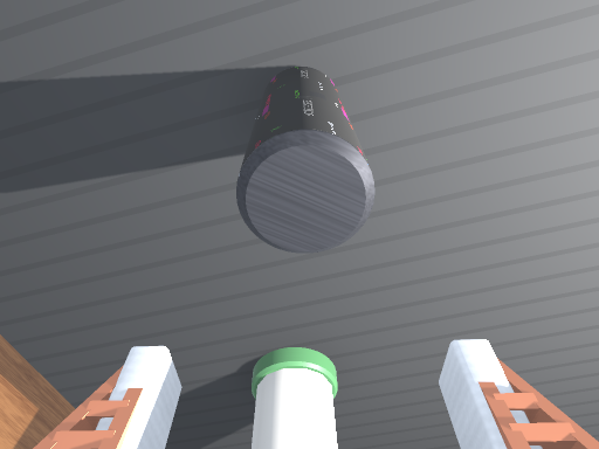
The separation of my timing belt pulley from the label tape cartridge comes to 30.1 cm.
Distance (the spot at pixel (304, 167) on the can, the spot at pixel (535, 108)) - 20.9 cm
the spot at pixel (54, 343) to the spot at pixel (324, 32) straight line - 38 cm
